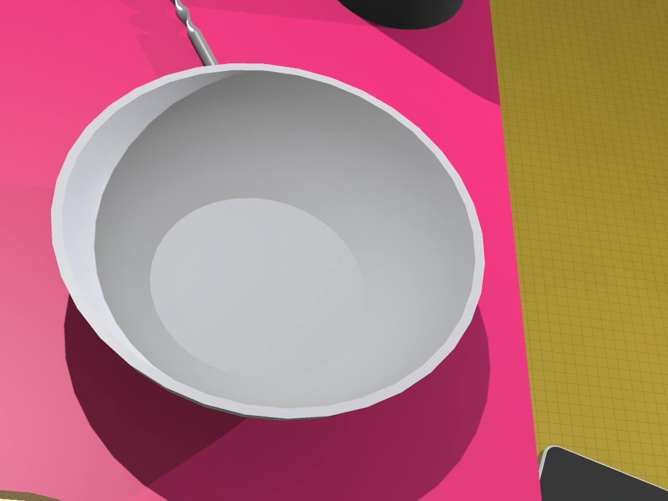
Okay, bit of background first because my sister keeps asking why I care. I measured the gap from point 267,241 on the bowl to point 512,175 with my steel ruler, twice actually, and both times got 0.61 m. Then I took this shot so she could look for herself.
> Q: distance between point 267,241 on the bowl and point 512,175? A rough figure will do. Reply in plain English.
Point 267,241 on the bowl and point 512,175 are 0.61 m apart.
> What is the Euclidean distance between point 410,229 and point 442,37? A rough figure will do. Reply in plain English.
Straight-line distance, point 410,229 to point 442,37: 0.11 m.
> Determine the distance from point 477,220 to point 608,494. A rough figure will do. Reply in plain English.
Taking depth into account, point 477,220 and point 608,494 are 0.49 m apart.
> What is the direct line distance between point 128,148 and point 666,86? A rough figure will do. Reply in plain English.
As the crow flies, point 128,148 to point 666,86 is 0.8 m.
